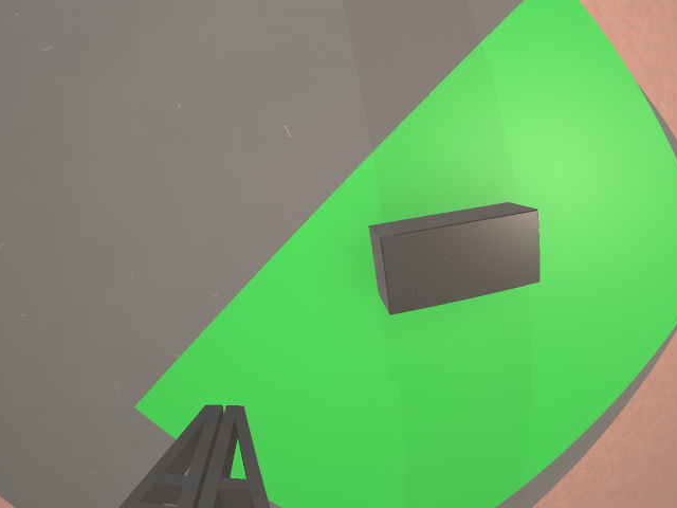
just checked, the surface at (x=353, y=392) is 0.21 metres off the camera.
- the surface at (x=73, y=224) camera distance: 0.176 metres
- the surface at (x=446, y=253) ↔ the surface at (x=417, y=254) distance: 0.013 metres
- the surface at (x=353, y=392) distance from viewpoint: 0.21 metres
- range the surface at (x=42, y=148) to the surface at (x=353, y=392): 0.223 metres
